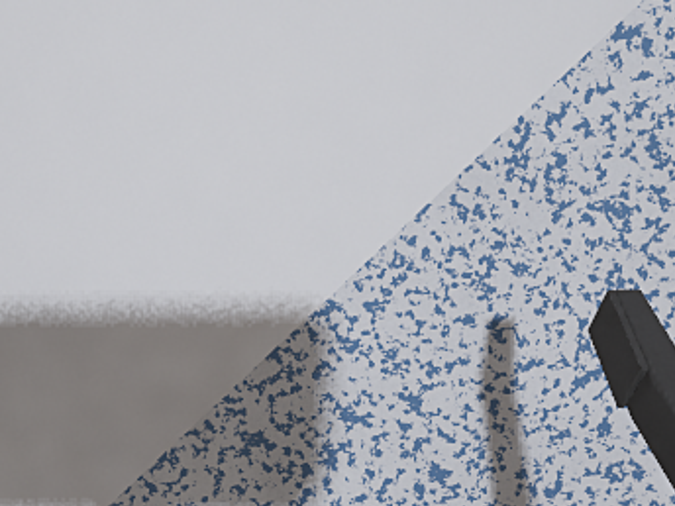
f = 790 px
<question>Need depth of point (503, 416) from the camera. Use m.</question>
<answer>I'd say 0.172 meters.</answer>
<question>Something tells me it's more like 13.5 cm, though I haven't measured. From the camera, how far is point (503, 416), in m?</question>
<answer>Around 0.172 meters.</answer>
